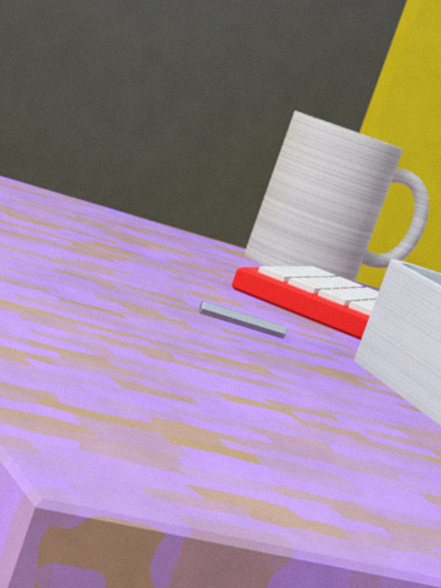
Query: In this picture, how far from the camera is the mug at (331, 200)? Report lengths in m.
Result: 1.079 metres
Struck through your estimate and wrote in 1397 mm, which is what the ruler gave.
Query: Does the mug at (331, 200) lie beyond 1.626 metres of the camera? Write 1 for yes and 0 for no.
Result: 0
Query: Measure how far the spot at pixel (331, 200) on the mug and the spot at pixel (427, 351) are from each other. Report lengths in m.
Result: 0.458 metres
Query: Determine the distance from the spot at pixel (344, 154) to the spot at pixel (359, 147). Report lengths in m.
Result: 0.015 metres
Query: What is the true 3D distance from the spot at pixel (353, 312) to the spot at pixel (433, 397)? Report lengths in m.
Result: 0.228 metres
